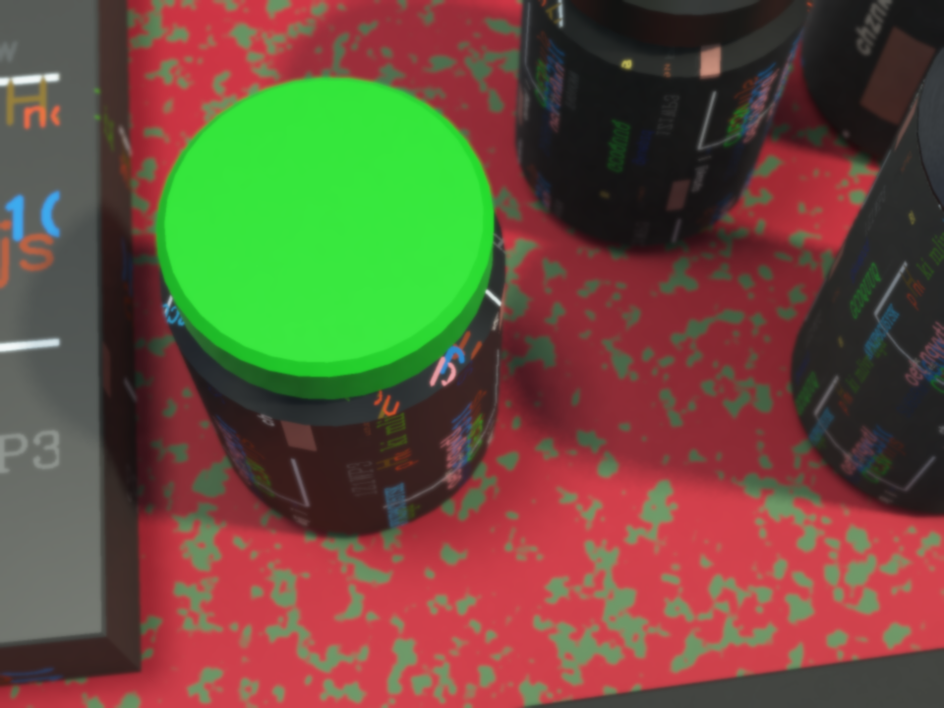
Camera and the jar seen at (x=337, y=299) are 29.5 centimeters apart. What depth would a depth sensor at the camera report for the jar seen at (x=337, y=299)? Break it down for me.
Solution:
Distance = 29.5 cm (from the question)
Answer: 29.5 cm
